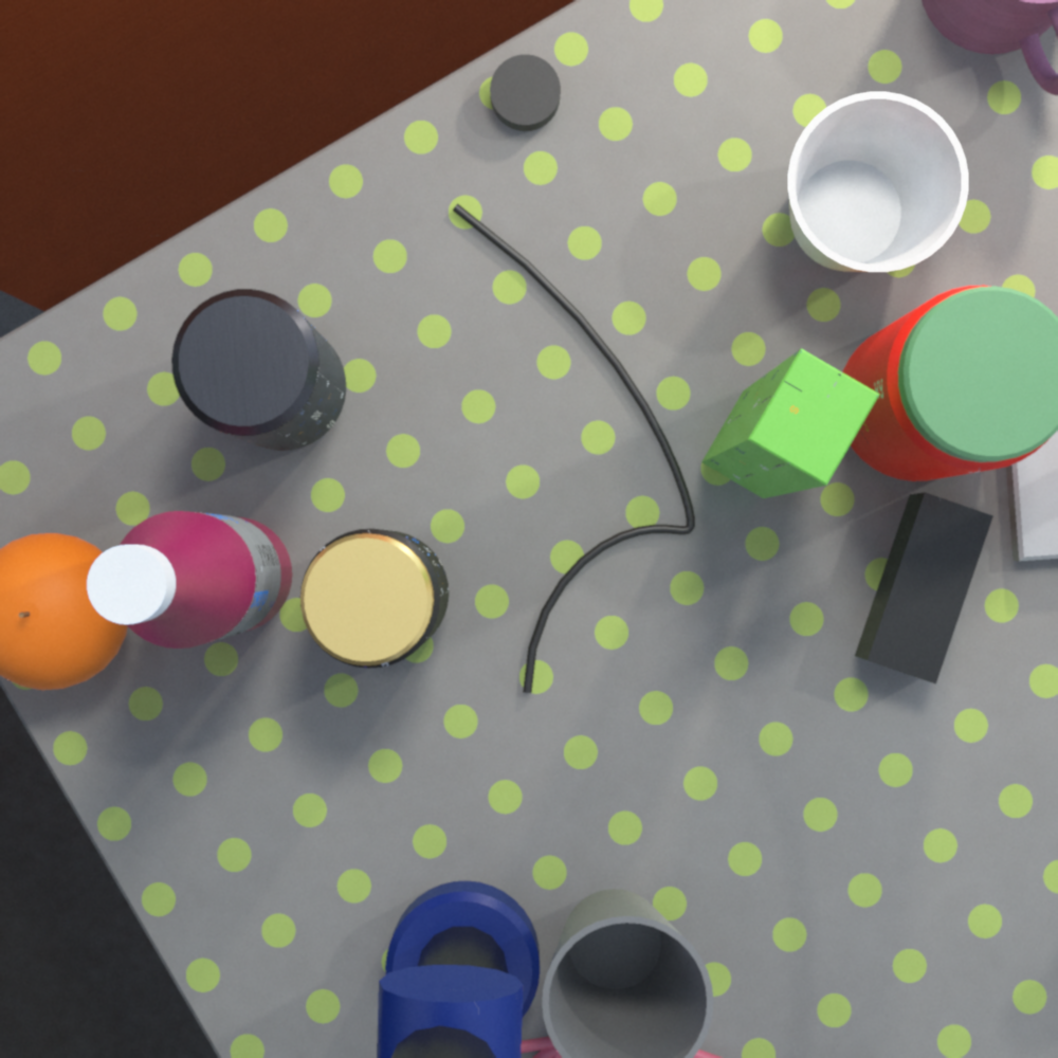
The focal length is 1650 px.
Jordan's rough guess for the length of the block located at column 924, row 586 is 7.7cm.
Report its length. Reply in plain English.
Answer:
I'd say 8.9cm.
